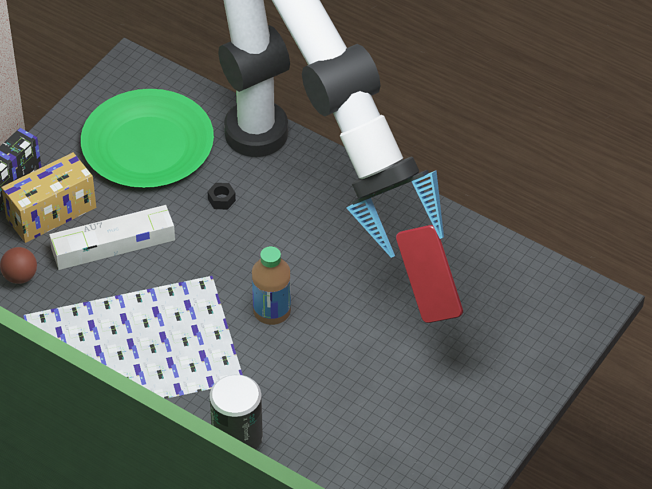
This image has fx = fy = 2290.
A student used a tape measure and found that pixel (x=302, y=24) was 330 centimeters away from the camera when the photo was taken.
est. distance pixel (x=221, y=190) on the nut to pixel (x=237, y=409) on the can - 51 centimeters
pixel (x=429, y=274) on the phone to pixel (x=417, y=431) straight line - 23 centimeters
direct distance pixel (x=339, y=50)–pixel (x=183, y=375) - 55 centimeters
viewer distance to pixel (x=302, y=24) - 330 centimeters
